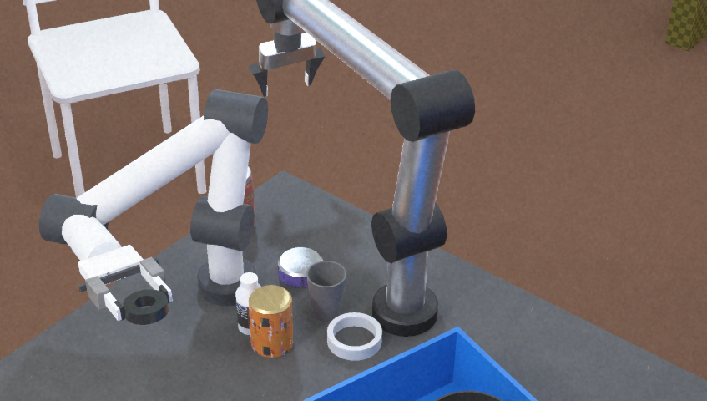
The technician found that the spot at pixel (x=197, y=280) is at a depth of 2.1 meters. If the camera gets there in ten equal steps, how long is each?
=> 0.21 meters
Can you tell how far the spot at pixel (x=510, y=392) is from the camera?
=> 1.79 meters
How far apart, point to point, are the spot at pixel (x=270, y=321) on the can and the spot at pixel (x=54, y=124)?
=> 2.02 meters
